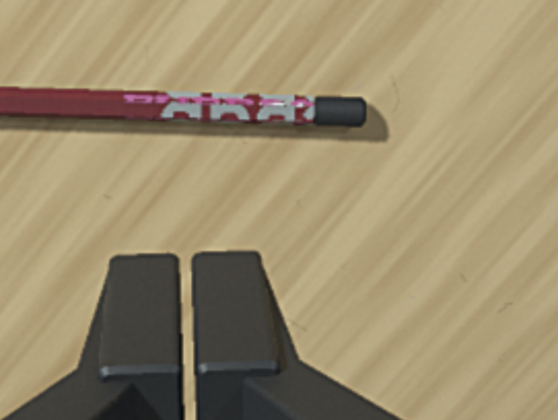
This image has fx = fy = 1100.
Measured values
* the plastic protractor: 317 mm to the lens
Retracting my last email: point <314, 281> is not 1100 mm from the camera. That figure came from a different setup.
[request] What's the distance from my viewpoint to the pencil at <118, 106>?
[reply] The camera is 269 mm from the pencil at <118, 106>.
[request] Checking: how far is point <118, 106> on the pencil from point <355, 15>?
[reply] About 63 mm apart.
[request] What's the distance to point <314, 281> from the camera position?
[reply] Estimated at 293 mm.
